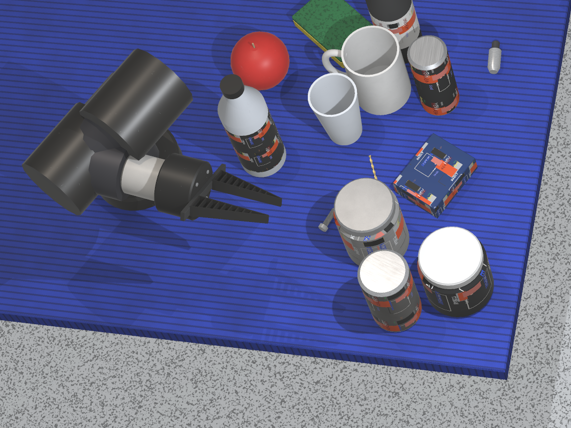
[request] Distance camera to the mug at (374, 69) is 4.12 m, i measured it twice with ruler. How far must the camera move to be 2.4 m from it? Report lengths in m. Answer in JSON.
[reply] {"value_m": 1.72}
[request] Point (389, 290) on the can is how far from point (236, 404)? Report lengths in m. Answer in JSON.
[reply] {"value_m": 1.28}
